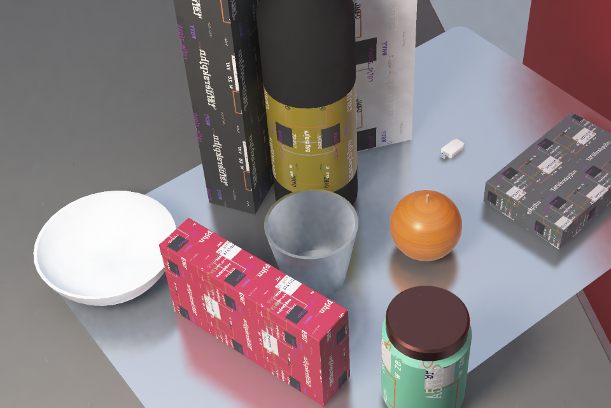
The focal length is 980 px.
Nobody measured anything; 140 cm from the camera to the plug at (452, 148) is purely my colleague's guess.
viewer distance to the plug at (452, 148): 106.3 cm
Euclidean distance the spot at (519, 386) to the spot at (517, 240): 17.1 cm
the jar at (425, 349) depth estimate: 76.2 cm
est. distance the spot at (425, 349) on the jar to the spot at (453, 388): 6.4 cm
